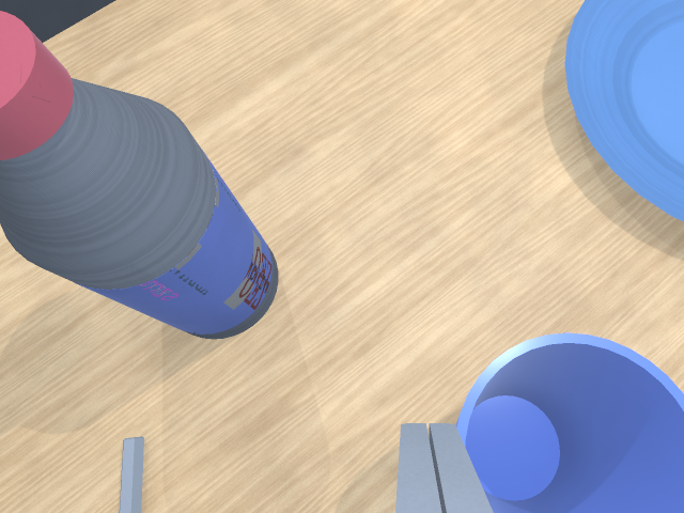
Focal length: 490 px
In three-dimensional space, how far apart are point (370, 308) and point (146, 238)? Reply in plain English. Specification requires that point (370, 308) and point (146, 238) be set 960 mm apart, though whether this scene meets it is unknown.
Close to 131 mm.
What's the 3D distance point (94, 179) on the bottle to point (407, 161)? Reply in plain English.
Looks like 179 mm.
